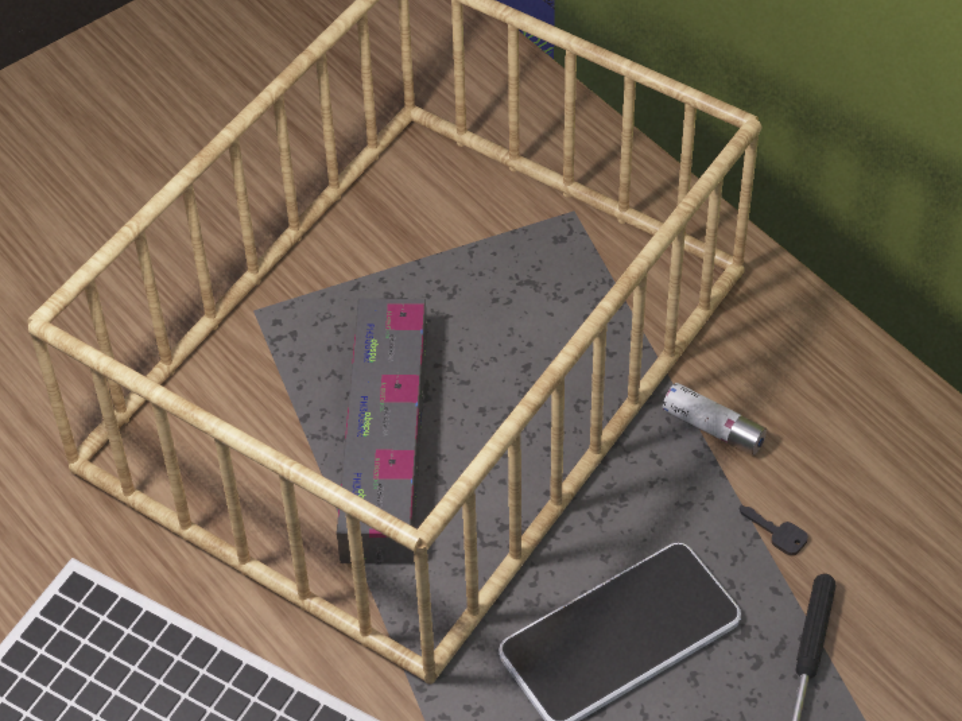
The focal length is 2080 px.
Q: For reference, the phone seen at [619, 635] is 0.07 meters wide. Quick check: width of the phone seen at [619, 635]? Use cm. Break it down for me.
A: Physical span ≈ 7.0 cm (your figure)
No estimate is needed, so the answer is 7.0 cm.
